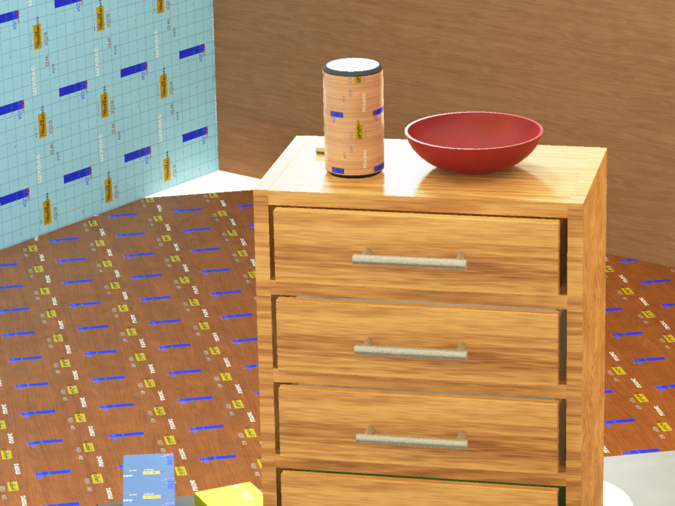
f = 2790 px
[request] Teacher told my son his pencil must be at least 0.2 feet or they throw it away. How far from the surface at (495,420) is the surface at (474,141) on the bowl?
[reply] 1.1 feet
